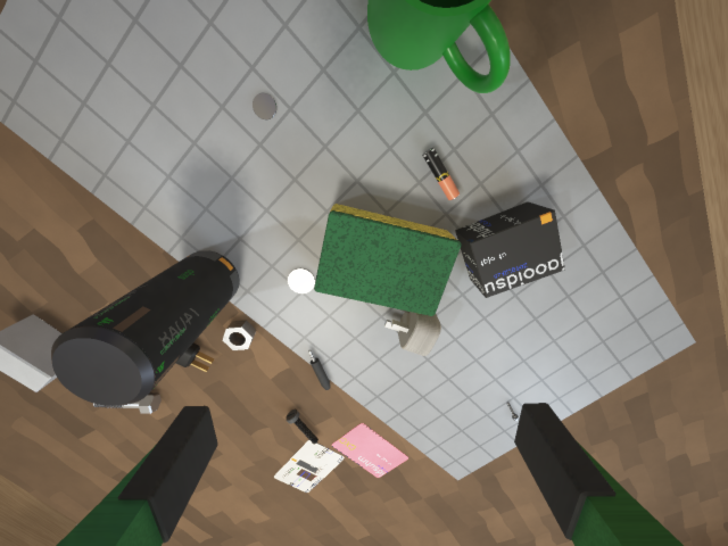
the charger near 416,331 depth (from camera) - 10.2 inches.
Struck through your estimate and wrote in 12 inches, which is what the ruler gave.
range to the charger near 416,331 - 12 inches.
